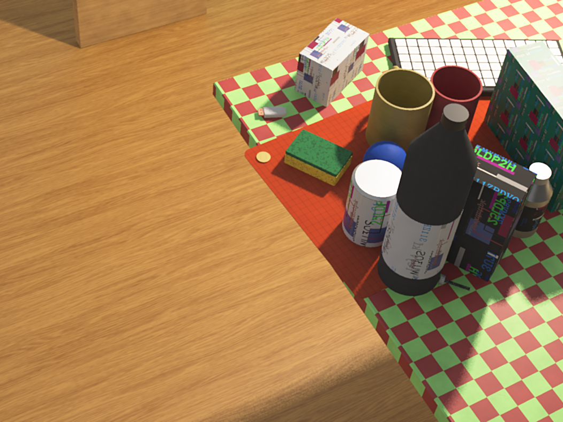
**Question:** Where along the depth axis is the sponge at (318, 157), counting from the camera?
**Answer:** approximately 4.9 feet

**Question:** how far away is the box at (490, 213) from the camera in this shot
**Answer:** approximately 4.3 feet

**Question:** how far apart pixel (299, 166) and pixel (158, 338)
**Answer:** approximately 3.3 feet

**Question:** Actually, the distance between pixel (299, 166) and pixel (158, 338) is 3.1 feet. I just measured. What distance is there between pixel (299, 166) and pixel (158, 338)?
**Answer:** 3.1 feet

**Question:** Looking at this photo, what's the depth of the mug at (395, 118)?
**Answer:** approximately 4.6 feet

